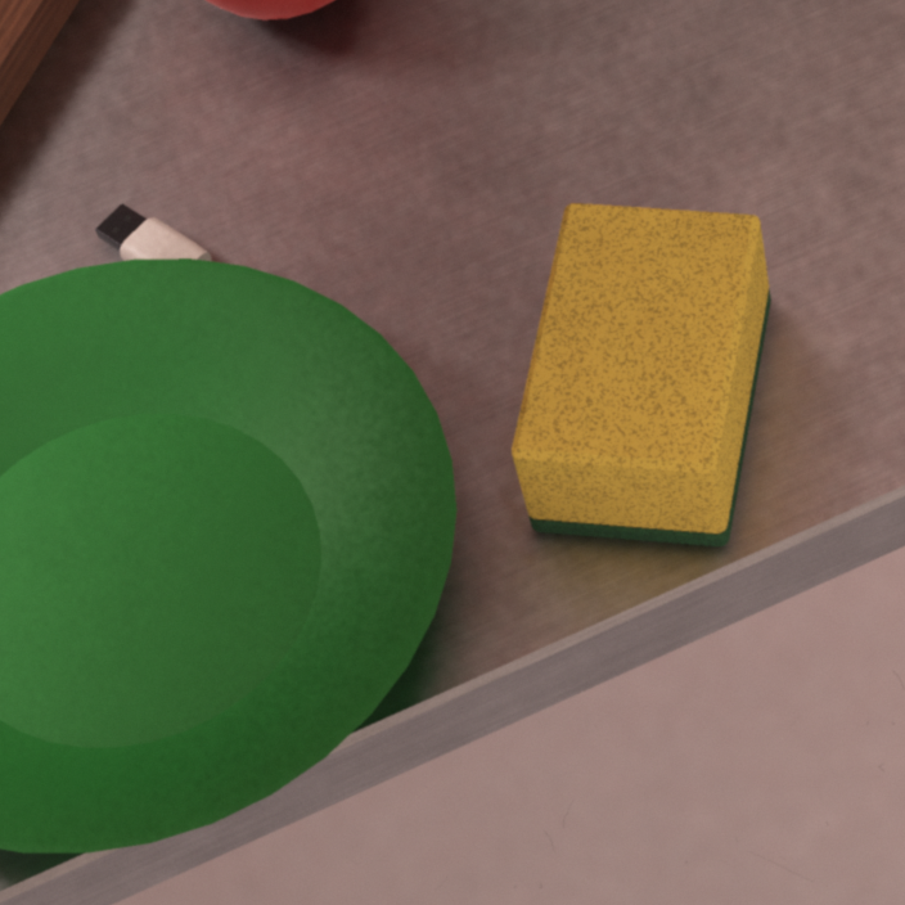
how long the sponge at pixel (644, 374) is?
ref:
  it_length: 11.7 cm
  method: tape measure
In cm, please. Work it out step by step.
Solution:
Physical size = 11.7 cm, as given
So the length is 11.7 cm.
